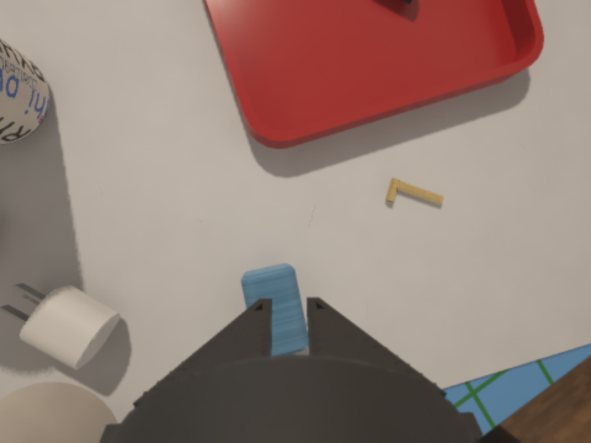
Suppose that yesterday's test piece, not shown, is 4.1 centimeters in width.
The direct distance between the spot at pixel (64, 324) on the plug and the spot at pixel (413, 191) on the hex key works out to 20.1 centimeters.
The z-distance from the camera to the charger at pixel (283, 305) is 18.7 centimeters.
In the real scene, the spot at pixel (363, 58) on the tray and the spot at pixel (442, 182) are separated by 9.2 centimeters, point to point.
